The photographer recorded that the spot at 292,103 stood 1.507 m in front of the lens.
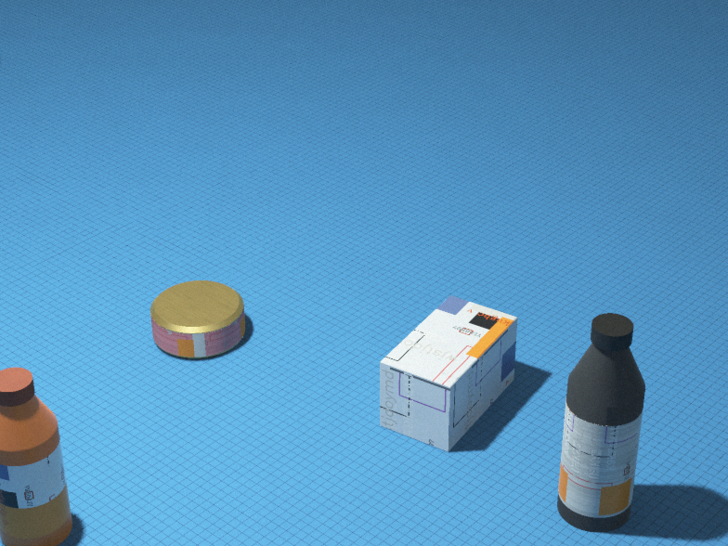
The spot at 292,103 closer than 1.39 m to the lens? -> no
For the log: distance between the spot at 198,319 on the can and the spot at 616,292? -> I get 0.345 m.
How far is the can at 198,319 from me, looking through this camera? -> Depth: 1.118 m.
